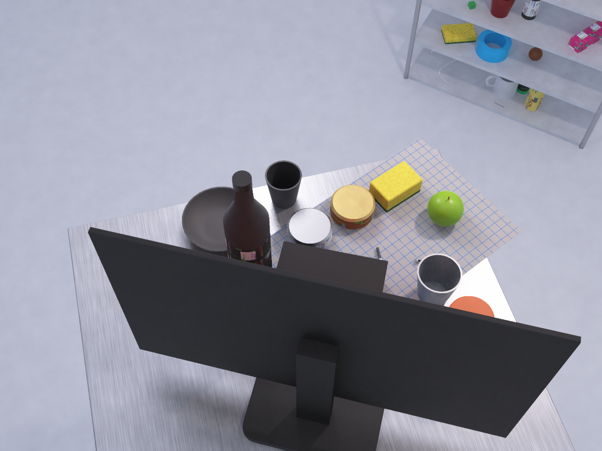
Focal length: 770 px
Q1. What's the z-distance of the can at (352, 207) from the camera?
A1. 57.1 inches

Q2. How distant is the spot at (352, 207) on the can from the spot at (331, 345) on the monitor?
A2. 18 inches

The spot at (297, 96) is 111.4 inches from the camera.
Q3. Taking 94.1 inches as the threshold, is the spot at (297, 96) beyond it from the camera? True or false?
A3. true

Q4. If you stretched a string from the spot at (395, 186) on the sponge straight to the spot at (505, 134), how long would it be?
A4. 55.4 inches

